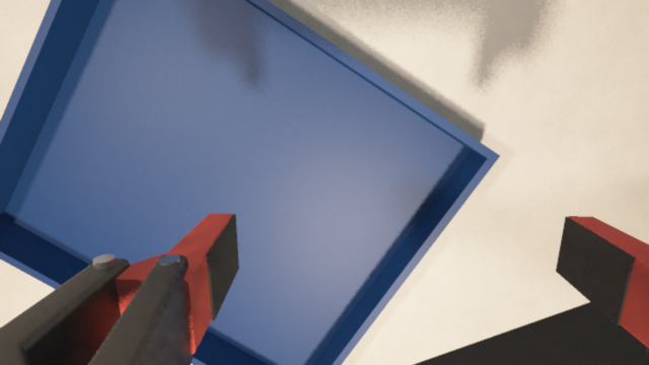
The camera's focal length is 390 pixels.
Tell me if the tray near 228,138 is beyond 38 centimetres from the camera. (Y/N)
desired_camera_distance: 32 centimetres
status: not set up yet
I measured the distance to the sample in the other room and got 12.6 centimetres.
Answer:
N.
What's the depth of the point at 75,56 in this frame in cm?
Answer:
About 24 centimetres.
